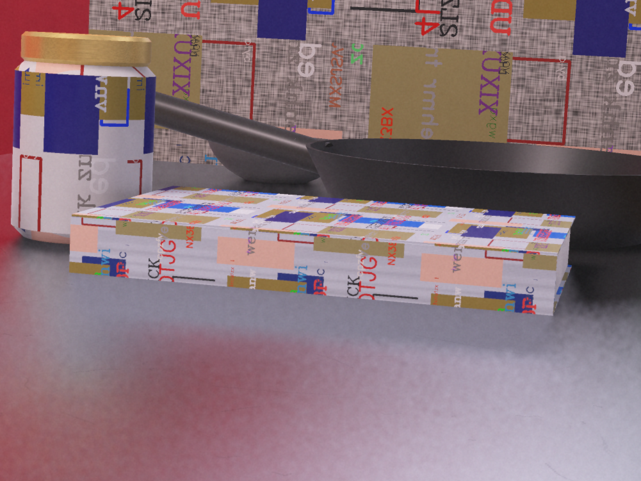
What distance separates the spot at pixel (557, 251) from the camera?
653 mm
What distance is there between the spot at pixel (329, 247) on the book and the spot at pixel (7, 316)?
151 mm
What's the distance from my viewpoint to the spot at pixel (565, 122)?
1381 mm
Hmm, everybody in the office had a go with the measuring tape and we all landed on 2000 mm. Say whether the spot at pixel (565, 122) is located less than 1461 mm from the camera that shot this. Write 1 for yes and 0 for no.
0
